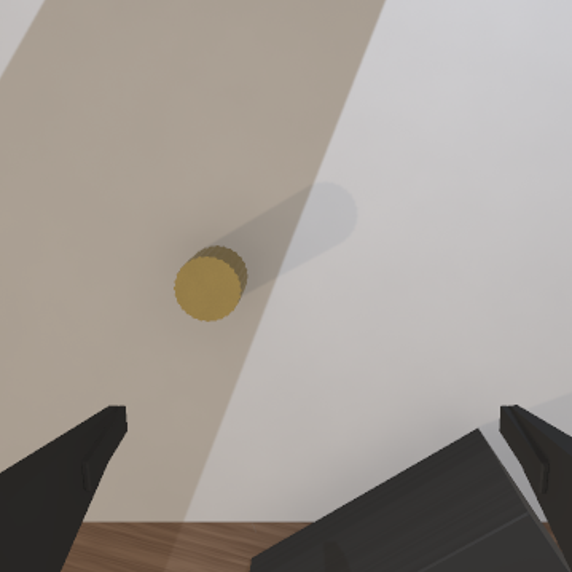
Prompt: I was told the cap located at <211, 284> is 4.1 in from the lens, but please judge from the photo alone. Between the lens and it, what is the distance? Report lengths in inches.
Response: 10 in.

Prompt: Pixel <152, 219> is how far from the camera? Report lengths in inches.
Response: 10.8 in.

